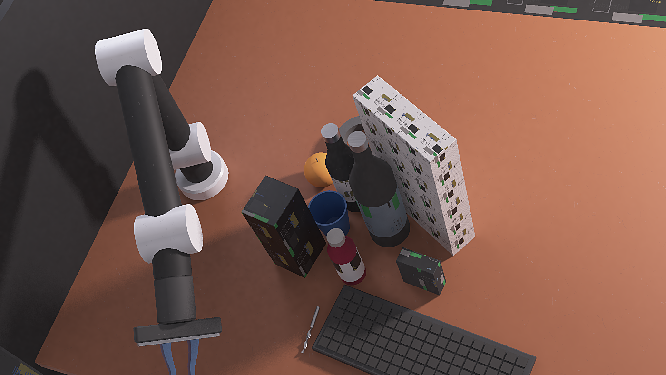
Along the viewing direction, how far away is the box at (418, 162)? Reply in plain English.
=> The range from the camera to the box at (418, 162) is 135 centimetres.
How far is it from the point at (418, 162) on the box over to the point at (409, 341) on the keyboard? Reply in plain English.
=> A straight line from the point at (418, 162) on the box to the point at (409, 341) on the keyboard would be 33 centimetres long.
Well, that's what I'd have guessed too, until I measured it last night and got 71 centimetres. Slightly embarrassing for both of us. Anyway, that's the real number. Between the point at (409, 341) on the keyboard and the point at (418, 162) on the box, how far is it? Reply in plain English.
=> Taking depth into account, the point at (418, 162) on the box and the point at (409, 341) on the keyboard are 71 centimetres apart.
